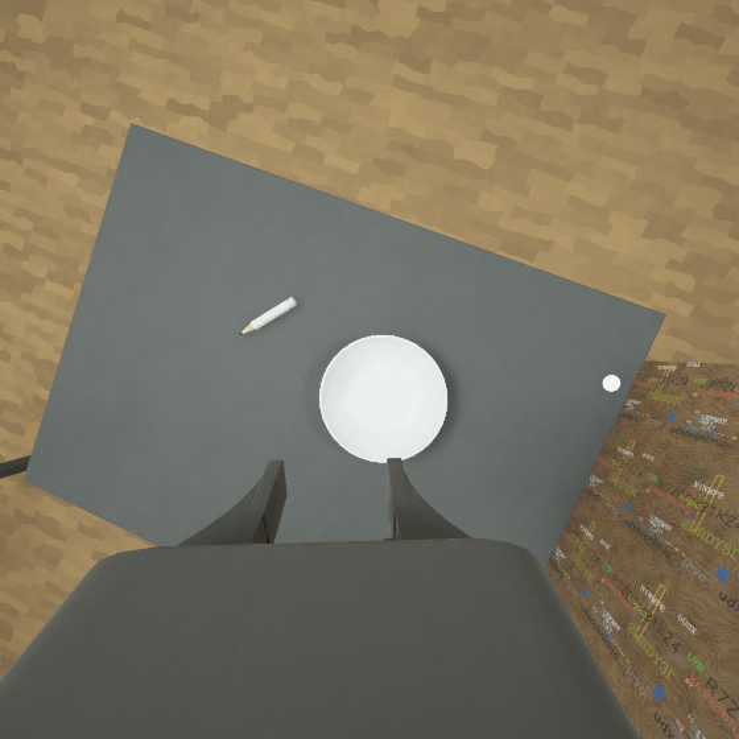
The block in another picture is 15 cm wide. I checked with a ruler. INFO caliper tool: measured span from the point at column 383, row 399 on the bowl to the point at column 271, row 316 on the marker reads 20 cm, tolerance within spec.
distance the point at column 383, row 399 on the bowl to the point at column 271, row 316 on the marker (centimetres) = 20
